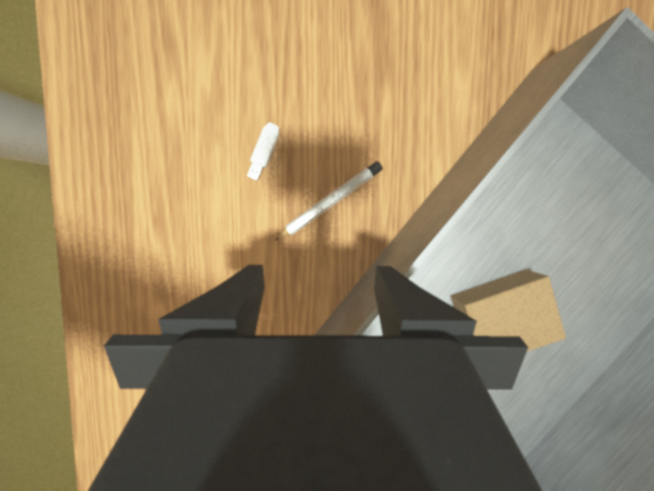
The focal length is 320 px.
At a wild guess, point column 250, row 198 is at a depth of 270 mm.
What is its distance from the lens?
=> 271 mm
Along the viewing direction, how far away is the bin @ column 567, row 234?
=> 275 mm
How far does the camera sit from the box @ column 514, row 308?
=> 250 mm
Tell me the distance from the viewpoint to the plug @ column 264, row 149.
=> 255 mm
